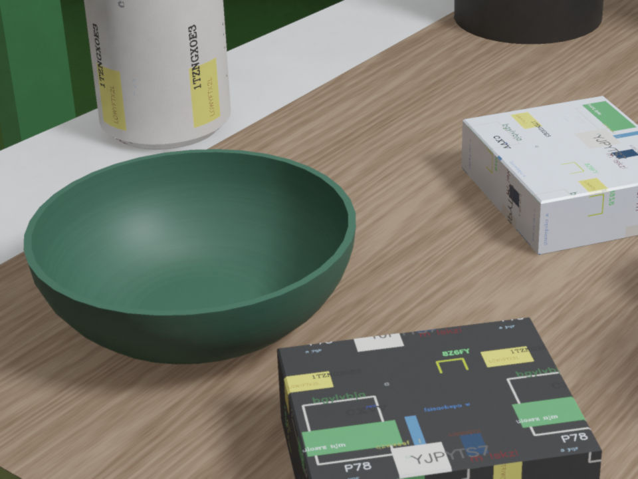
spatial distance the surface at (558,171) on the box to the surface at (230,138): 180 millimetres
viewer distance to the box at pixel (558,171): 602 millimetres
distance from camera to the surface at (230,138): 702 millimetres
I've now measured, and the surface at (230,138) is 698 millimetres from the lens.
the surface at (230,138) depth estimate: 698 millimetres
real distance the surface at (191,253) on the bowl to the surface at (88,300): 102 millimetres
